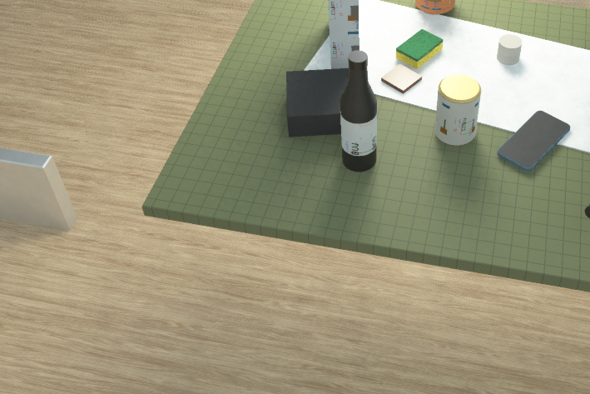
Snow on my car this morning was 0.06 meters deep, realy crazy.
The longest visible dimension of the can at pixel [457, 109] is 0.12 meters.
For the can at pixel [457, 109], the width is 0.07 meters.
